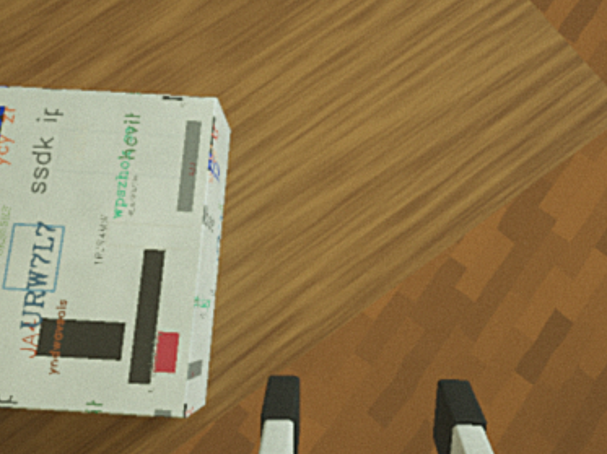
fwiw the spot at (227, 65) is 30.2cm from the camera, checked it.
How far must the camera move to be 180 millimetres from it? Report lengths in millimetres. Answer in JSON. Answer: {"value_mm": 122}
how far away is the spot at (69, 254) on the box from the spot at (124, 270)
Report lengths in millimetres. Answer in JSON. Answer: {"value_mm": 26}
